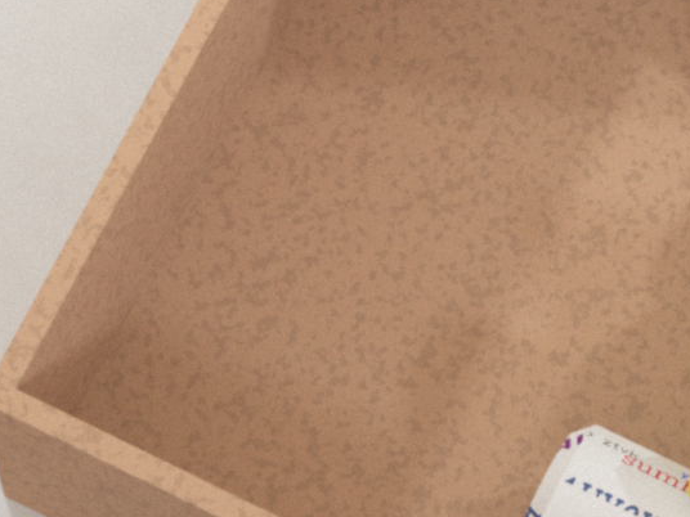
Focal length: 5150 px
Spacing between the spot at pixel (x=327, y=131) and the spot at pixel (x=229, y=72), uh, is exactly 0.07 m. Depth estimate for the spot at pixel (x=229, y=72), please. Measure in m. 2.03 m
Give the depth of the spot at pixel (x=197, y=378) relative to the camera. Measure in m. 2.05 m
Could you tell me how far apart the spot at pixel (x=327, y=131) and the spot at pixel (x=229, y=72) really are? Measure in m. 0.07 m
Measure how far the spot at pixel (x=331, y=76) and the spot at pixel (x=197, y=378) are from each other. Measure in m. 0.14 m
